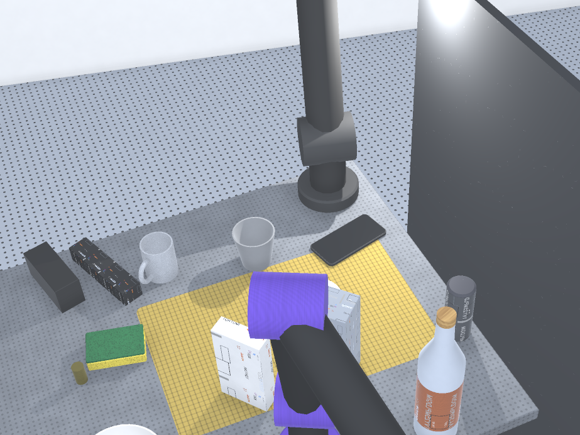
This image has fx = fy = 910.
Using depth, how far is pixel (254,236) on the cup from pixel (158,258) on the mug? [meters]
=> 0.21 meters
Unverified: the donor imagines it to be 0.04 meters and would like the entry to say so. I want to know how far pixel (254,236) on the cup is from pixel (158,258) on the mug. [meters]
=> 0.21 meters
